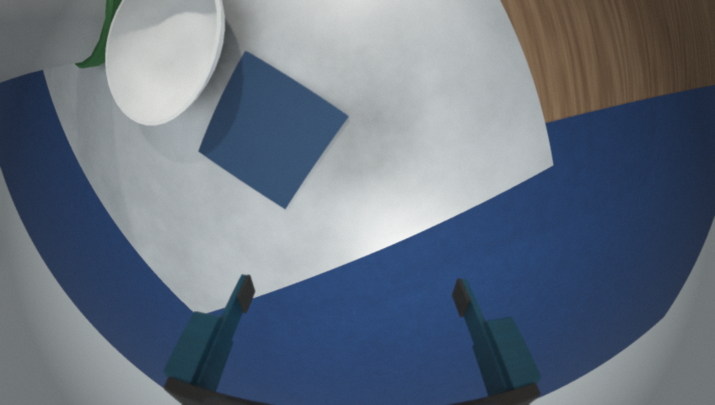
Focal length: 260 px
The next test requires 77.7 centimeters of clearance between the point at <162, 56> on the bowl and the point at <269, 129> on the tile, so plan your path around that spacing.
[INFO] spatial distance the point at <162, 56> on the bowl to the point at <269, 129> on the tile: 11.6 centimeters
